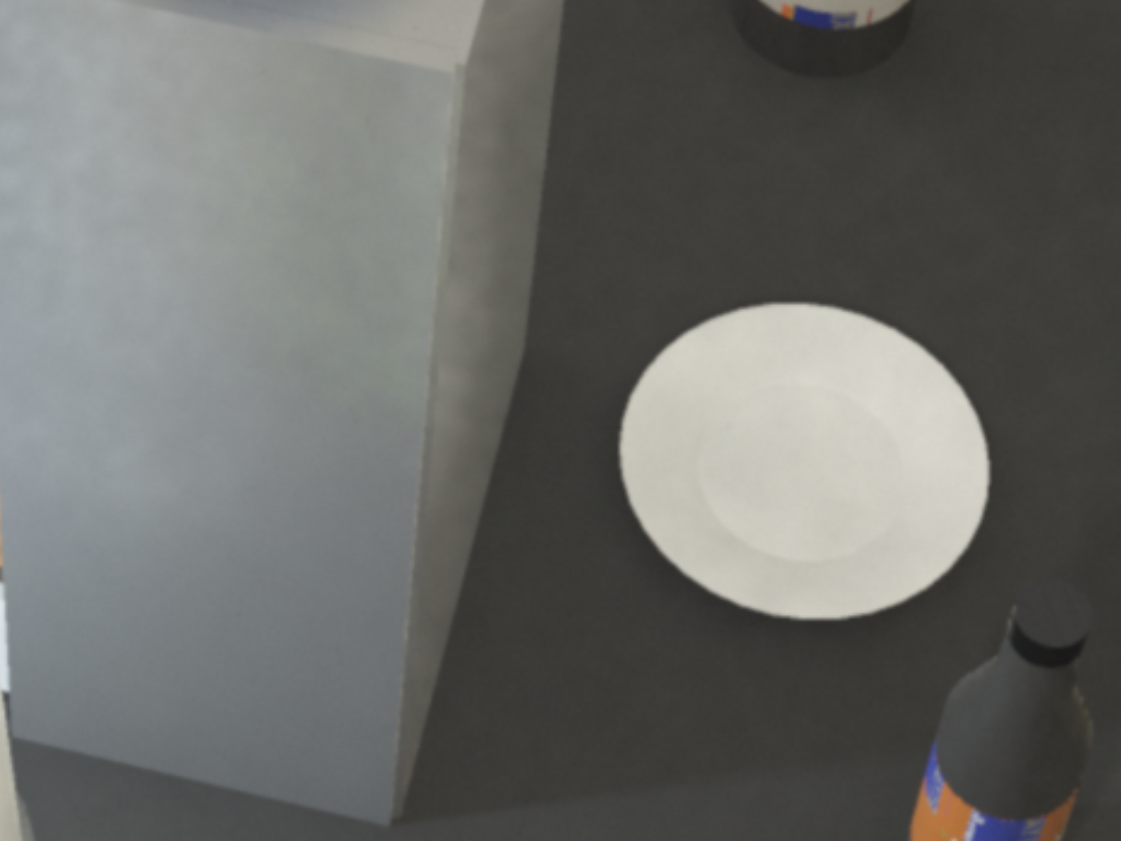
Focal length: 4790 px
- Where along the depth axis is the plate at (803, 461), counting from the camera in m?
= 2.15
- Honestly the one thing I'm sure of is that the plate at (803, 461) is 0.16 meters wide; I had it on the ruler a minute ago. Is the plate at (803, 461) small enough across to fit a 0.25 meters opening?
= Yes
